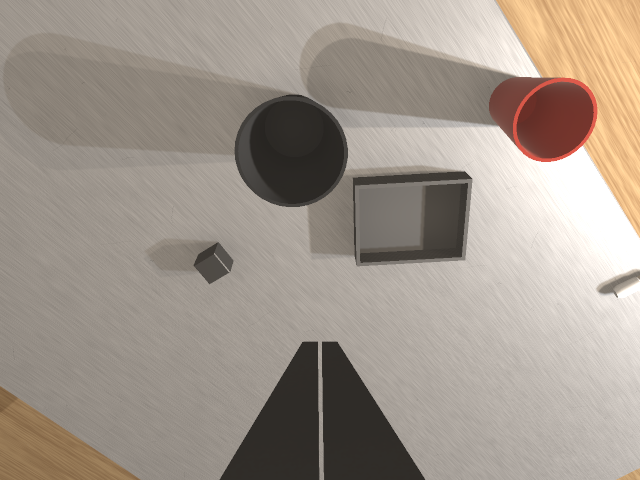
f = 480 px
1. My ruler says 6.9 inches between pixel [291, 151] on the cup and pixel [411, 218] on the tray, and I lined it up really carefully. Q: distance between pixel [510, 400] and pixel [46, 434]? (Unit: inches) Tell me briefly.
Straight line: 78.1 inches.
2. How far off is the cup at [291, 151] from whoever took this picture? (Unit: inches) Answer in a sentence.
It's 22.6 inches away.
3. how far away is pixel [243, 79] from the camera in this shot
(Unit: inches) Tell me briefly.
21.4 inches.
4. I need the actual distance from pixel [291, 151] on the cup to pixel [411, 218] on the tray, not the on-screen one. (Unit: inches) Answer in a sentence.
That's given as 6.9 inches.
